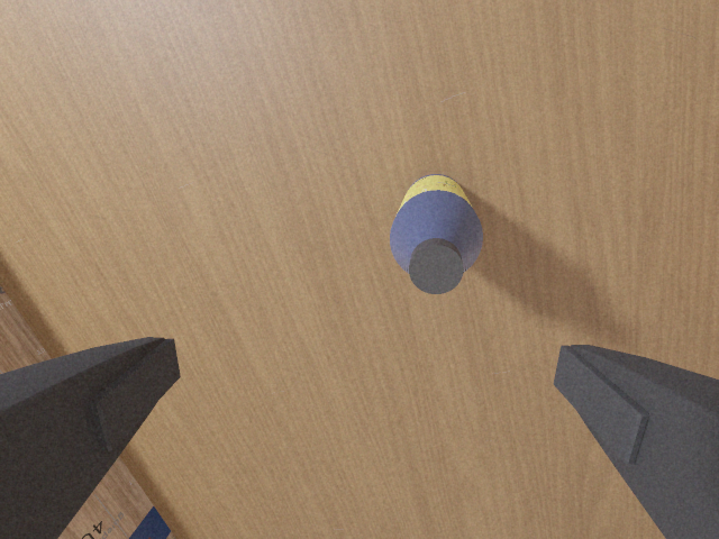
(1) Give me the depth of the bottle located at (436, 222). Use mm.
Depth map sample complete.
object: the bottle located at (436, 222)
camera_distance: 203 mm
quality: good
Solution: 203
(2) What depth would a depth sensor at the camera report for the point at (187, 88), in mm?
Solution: 363
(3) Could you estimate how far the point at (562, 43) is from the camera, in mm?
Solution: 282
